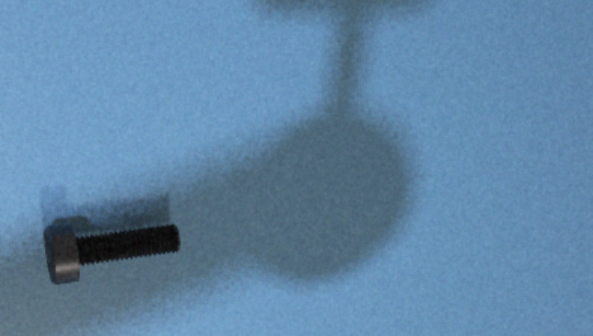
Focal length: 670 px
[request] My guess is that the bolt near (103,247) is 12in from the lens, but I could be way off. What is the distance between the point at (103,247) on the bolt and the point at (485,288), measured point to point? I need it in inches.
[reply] 10.8in
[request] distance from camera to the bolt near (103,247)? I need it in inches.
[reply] 12.8in
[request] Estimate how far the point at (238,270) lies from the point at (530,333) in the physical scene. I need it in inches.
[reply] 9.4in
